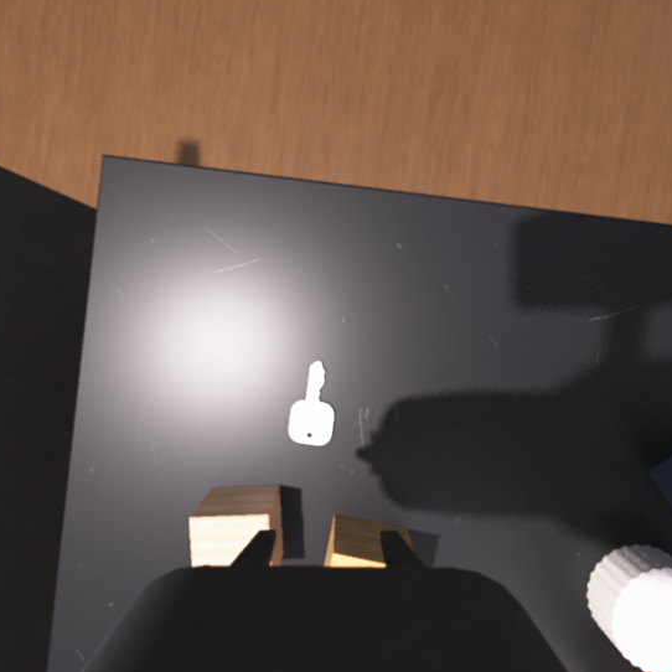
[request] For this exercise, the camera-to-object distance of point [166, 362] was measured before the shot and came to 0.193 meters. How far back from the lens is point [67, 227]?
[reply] 0.334 meters
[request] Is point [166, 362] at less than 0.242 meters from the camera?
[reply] Yes
